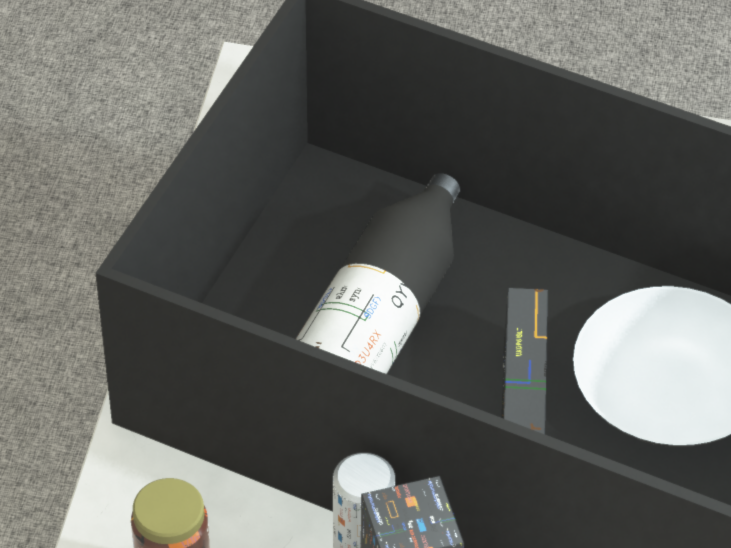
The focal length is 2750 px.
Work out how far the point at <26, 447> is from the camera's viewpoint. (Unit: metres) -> 3.34 m
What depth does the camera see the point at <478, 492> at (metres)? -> 2.36 m
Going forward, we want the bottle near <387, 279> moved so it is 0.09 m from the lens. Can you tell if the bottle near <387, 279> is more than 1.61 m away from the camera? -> yep
